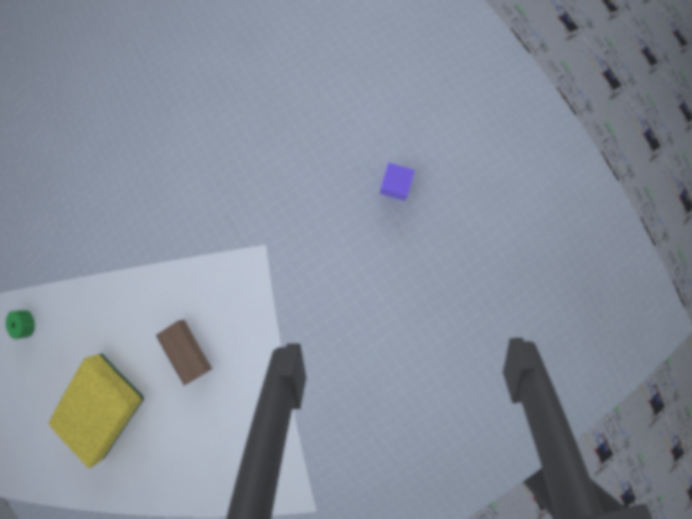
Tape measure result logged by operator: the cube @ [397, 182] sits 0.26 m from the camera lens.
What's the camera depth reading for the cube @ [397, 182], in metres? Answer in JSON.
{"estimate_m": 0.26}

